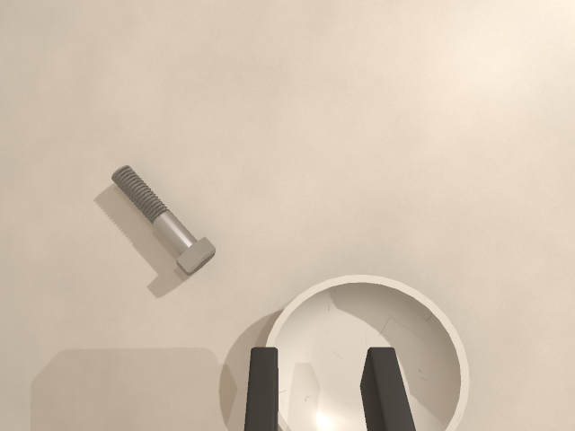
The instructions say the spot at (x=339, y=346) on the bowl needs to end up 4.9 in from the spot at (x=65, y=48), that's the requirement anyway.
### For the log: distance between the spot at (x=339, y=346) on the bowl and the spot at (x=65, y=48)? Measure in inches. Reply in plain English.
As the crow flies, the spot at (x=339, y=346) on the bowl to the spot at (x=65, y=48) is 7.3 in.

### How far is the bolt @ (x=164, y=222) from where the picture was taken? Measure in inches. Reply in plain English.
The camera sees the bolt @ (x=164, y=222) at a depth of 6.3 in.

